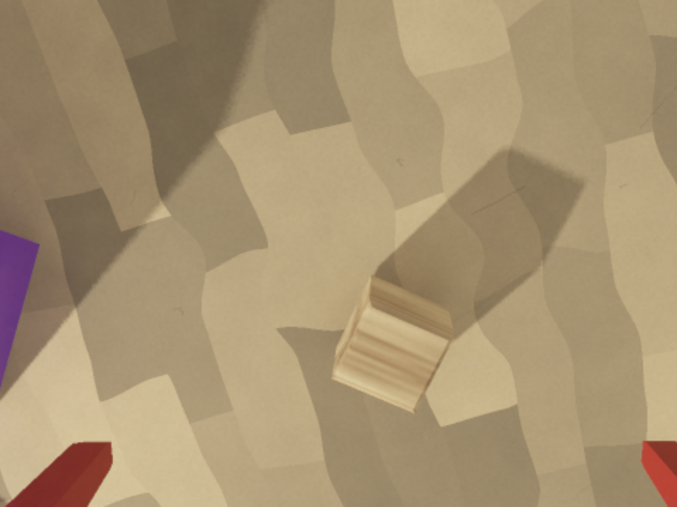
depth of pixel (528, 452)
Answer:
about 200 mm
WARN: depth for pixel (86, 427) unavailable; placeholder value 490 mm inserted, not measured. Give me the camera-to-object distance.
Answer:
about 205 mm
